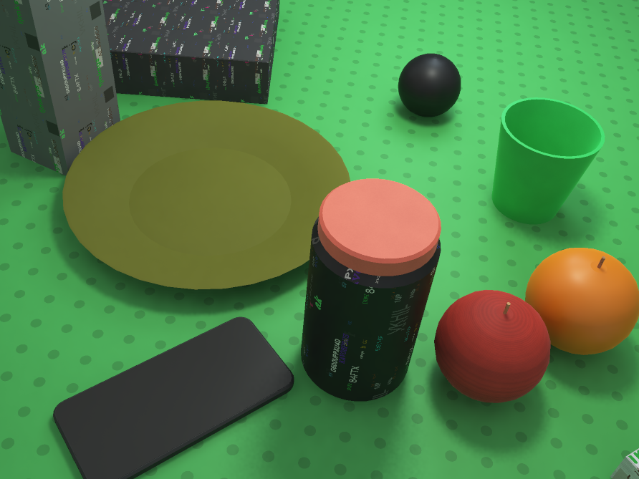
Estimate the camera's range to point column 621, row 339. 52.7 centimeters
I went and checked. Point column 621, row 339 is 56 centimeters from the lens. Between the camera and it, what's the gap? 56 centimeters
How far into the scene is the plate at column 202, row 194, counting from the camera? 69.8 centimeters
